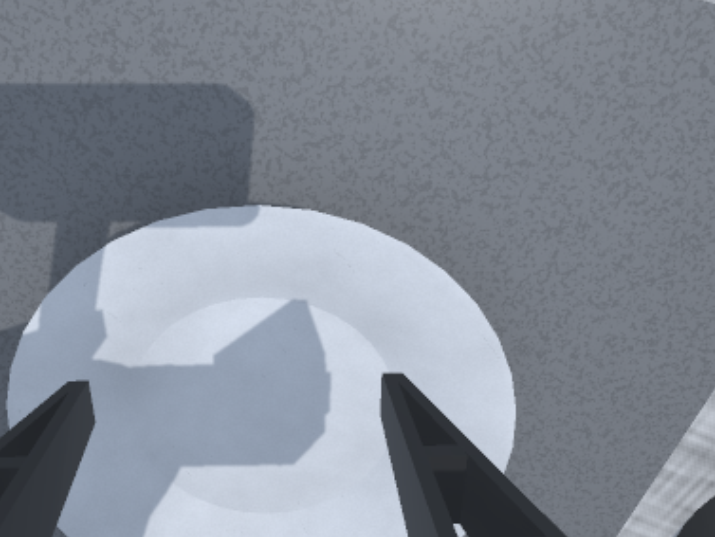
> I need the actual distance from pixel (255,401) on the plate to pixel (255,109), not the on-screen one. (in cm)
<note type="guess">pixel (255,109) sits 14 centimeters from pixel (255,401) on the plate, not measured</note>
10.1 centimeters
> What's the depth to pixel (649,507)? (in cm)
26 centimeters
